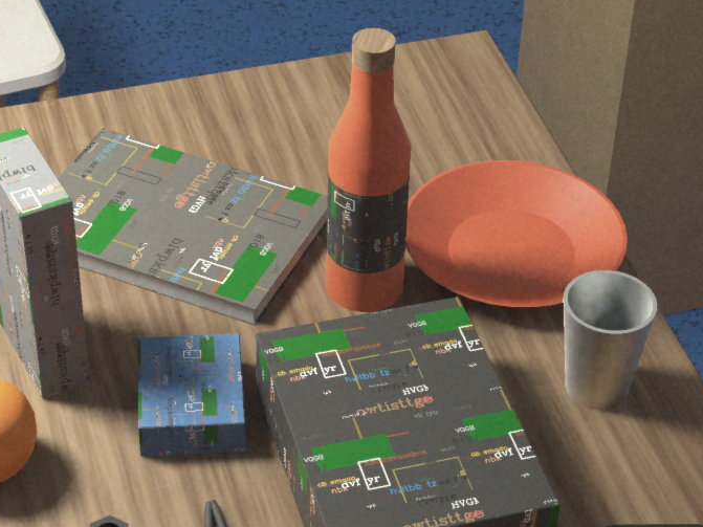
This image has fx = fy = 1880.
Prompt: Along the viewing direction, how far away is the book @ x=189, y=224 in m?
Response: roughly 1.48 m

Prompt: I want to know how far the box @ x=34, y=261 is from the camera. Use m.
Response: roughly 1.27 m

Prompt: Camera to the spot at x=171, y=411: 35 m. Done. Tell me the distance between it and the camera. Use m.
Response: It looks closer to 1.31 m, so I'd double-check that 35 m.

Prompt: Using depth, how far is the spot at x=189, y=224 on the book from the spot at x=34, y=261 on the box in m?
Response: roughly 0.23 m

